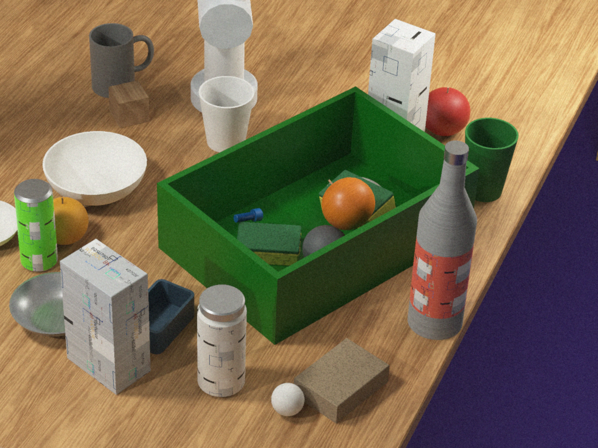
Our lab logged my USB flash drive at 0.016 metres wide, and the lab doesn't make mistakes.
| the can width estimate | 0.05 metres |
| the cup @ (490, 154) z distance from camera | 2.37 metres |
